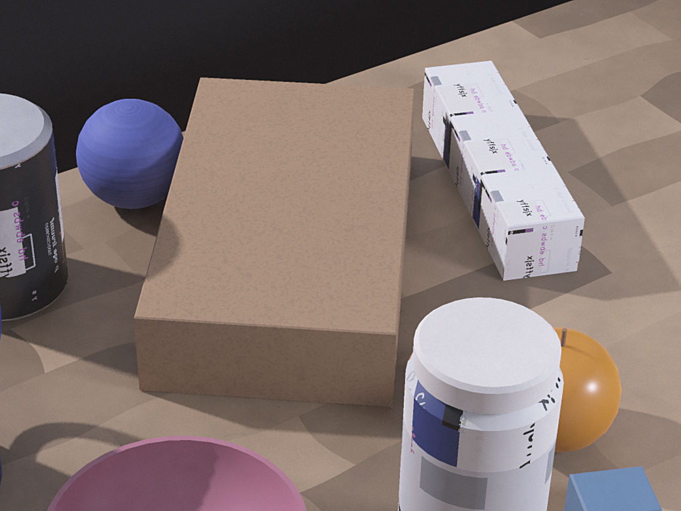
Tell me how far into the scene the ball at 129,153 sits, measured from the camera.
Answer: 956 mm.
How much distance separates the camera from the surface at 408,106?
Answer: 1004 mm.
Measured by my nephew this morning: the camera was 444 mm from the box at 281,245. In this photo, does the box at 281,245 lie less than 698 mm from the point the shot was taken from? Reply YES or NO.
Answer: YES.
